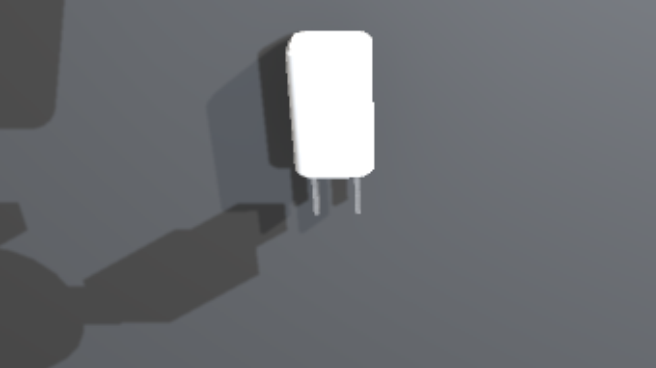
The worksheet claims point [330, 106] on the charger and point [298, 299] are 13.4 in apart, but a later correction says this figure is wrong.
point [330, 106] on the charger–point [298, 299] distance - 3.4 in
